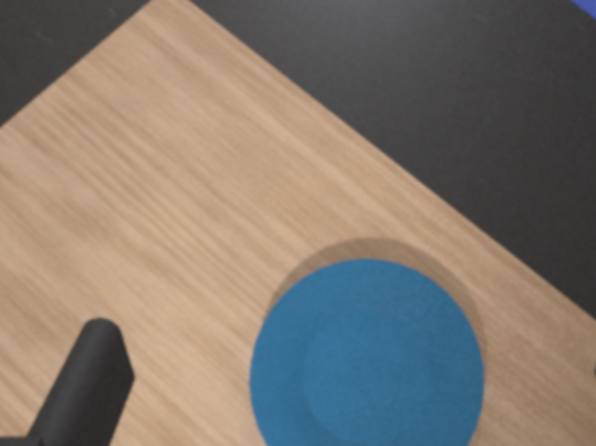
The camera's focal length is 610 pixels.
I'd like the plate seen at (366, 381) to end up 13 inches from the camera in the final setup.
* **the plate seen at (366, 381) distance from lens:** 15.5 inches.
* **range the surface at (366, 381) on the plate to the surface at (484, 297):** 3.9 inches.
